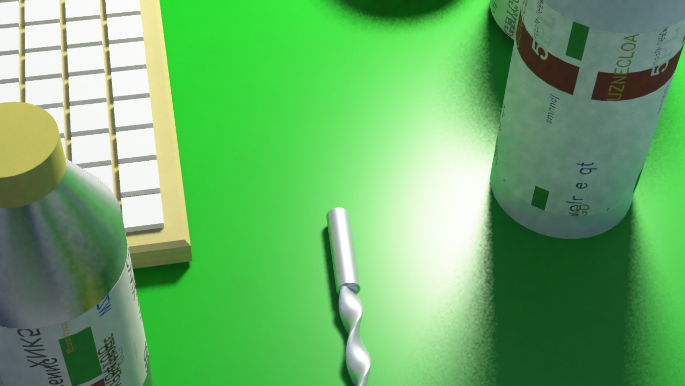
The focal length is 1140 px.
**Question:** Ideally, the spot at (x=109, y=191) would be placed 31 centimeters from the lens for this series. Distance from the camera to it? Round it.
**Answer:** 36 centimeters

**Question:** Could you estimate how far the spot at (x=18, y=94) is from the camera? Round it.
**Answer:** 50 centimeters

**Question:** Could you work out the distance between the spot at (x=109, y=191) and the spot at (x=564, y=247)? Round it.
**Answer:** 20 centimeters

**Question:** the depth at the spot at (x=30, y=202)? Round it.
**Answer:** 33 centimeters

